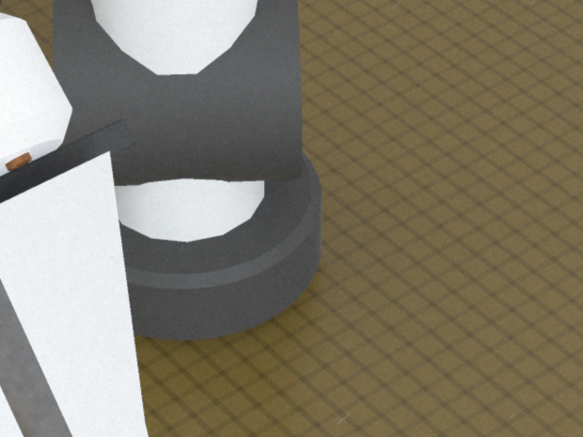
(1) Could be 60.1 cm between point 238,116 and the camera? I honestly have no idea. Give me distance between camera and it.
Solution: 80.7 cm from the camera.
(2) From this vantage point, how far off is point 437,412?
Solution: Its depth is about 83.6 cm.
